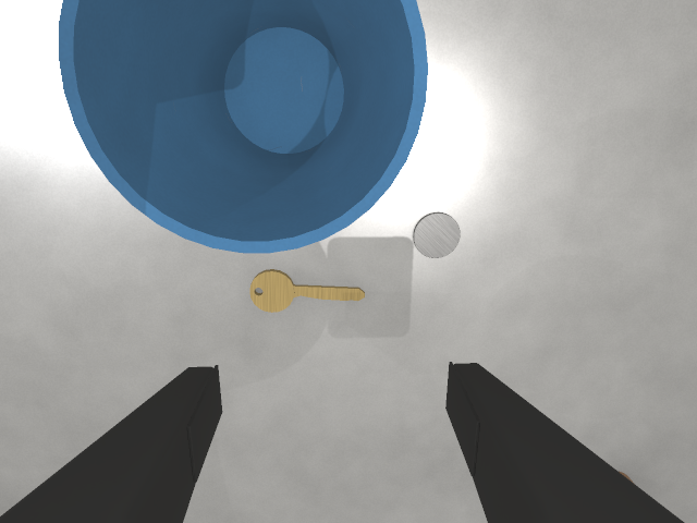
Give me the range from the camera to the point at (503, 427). Estimated at 102 millimetres.
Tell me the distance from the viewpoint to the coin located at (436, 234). 216 millimetres or so.
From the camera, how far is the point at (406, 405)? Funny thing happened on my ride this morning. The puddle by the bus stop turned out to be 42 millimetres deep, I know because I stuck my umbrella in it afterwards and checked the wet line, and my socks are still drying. It's roughly 247 millimetres from the lens.
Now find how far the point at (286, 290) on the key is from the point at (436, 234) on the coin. Roughly 74 millimetres in a straight line.
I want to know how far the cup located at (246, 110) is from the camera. It's 193 millimetres away.
